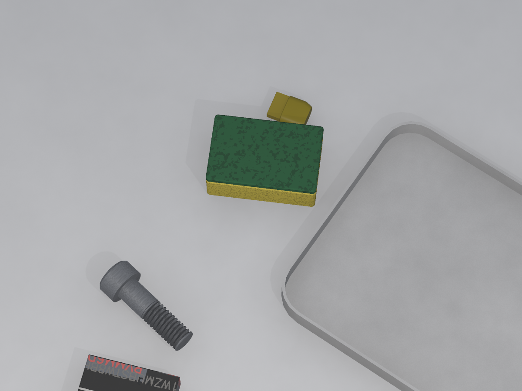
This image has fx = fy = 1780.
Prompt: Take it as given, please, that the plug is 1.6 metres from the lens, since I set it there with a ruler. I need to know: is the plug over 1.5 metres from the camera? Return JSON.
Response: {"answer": true}

